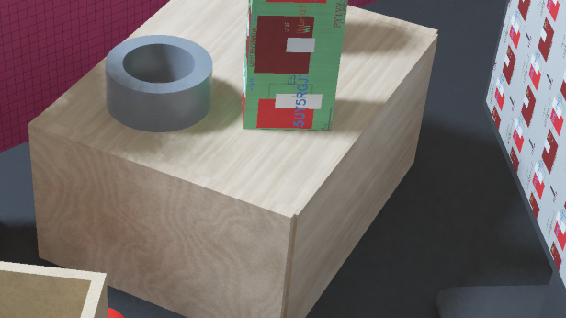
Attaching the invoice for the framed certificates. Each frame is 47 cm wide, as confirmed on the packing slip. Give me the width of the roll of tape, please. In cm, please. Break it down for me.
Distance: about 121.6 cm
Edge pixels: (106, 83), (211, 83)
Size in pixels = 211 - 106 = 105 px
Focal length: about 1180 px
Real size = distance * size in pixels / focal length = 121.6 * 105 / 1180 = 10.8 cm
